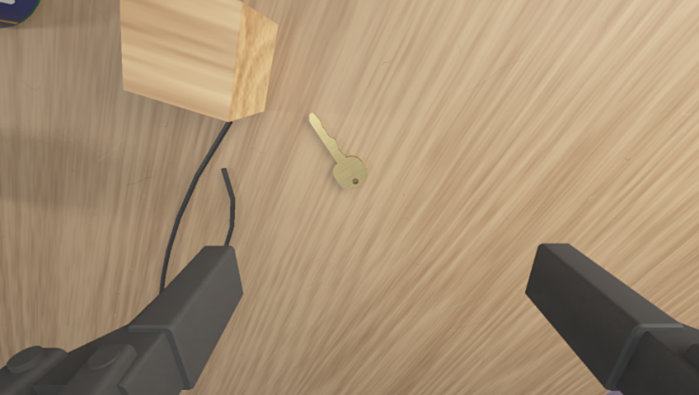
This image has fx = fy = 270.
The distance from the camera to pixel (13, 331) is 25.4 centimeters.
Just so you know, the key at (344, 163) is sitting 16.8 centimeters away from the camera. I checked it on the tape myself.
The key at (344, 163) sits 16.8 centimeters from the camera.
